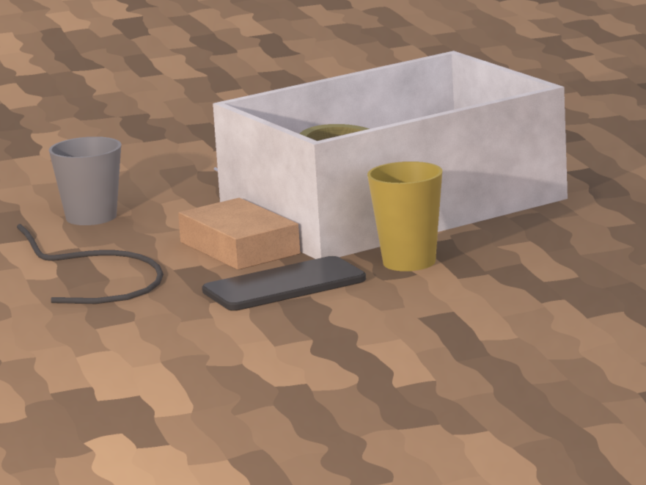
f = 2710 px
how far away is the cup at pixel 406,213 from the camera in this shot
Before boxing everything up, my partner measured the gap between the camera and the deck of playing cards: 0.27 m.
Approximately 2.59 m.
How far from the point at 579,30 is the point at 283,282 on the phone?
Looks like 1 m.
